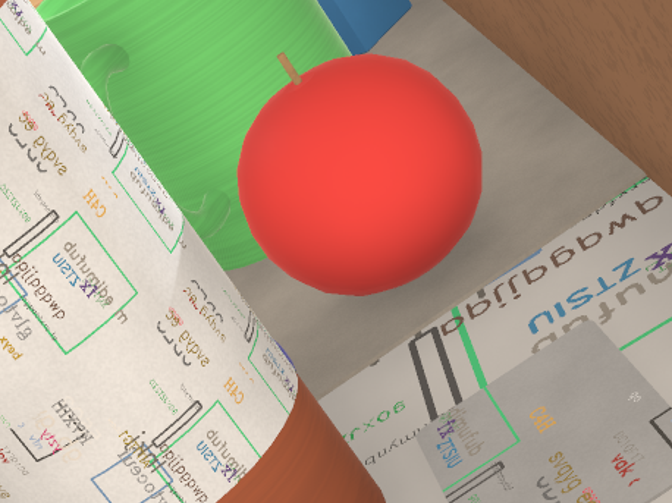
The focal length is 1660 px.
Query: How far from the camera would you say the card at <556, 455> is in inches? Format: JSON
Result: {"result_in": 14.8}
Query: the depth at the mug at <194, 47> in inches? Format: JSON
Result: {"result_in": 22.2}
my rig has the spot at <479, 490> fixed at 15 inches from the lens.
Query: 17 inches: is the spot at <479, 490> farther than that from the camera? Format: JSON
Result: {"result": false}
